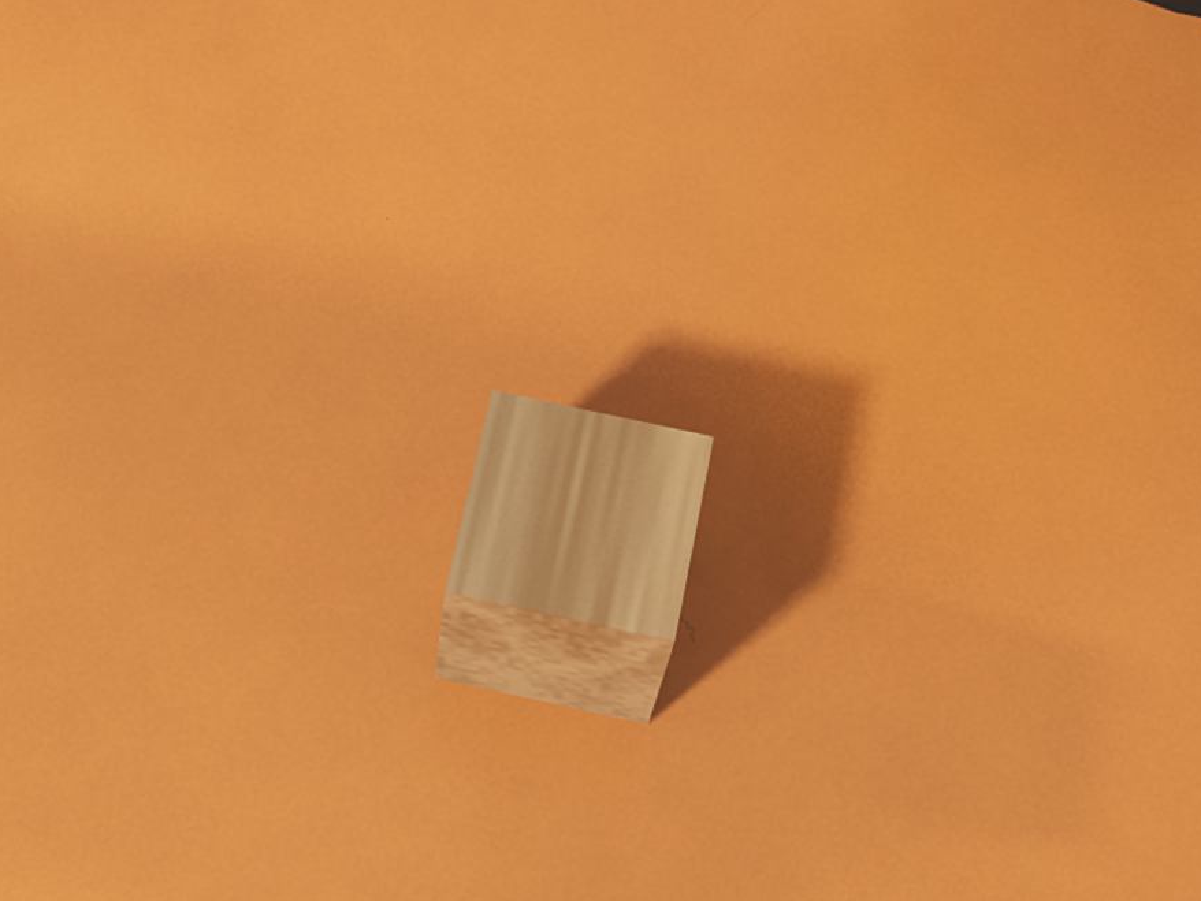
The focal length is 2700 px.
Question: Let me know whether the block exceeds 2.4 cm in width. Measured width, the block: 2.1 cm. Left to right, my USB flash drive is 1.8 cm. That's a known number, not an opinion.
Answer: No

